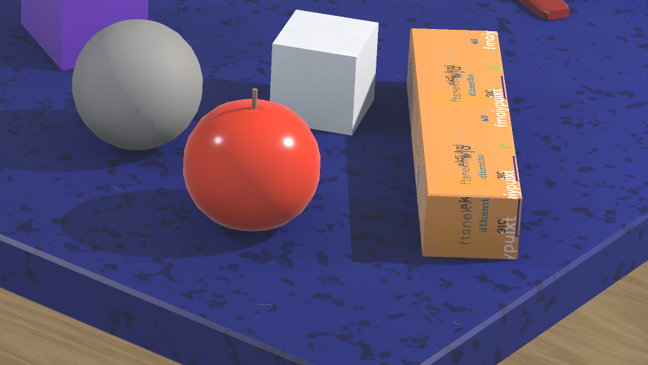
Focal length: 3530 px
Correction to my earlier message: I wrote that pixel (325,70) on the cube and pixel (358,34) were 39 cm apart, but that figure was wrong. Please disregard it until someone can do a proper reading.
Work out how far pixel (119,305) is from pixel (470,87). about 24 cm
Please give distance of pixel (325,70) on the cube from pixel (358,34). about 3 cm
